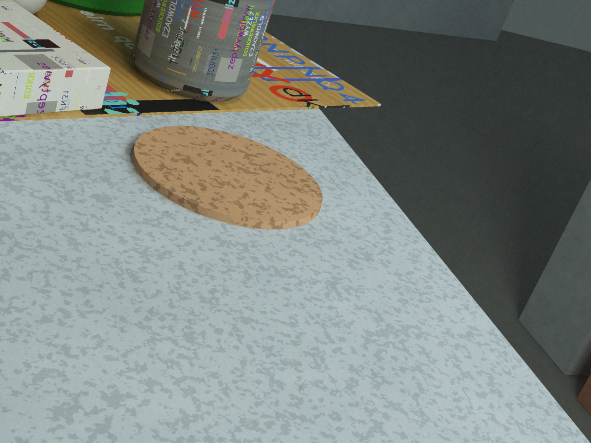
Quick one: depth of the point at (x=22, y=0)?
Seen from the camera, the point at (x=22, y=0) lies at a depth of 52.4 centimetres.

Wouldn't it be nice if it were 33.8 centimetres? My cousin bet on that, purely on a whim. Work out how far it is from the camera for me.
Along the camera's viewing axis, the point at (x=22, y=0) is 52.4 centimetres out.

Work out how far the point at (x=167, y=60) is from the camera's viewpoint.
The distance between the lens and the point at (x=167, y=60) is 49.4 centimetres.

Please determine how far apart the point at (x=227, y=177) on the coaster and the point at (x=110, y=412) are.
As the crow flies, the point at (x=227, y=177) on the coaster to the point at (x=110, y=412) is 17.8 centimetres.

